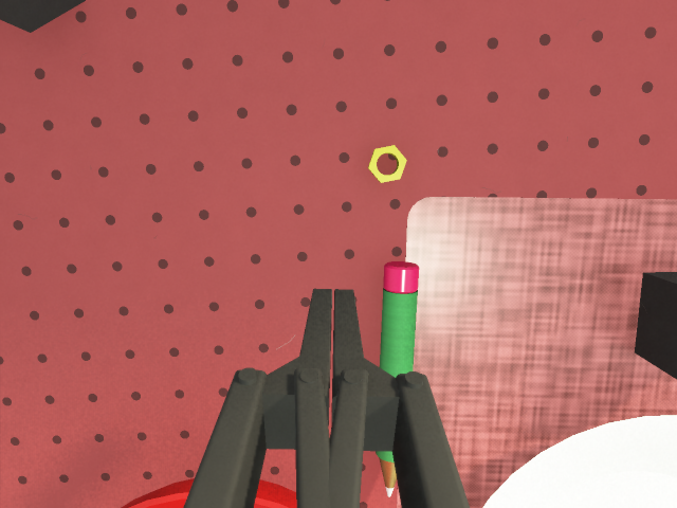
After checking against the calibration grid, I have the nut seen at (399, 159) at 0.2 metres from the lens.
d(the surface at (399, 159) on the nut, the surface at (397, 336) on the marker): 0.08 metres.
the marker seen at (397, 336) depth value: 0.21 metres.
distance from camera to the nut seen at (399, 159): 0.2 metres.
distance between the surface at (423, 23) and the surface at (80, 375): 0.23 metres.
